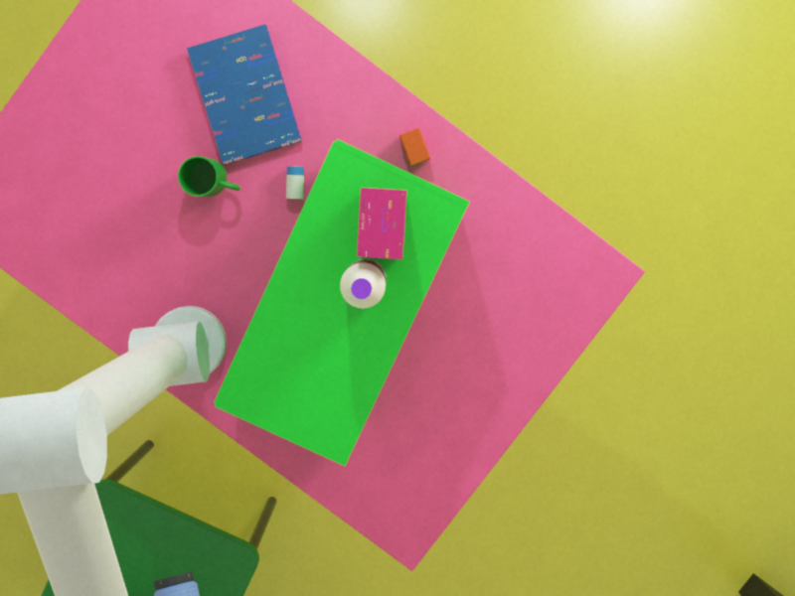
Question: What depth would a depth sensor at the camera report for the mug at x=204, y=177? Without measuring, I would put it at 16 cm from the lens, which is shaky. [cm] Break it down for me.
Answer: Actual span: about 8.9 cm
Opposite edges: (178, 176), (227, 176)
Span in the image = 227 - 178 = 49 px
Focal length: about 1050 px
Depth = focal length * actual span / span in the image = 1050 * 8.9 / 49 = 190.7 cm
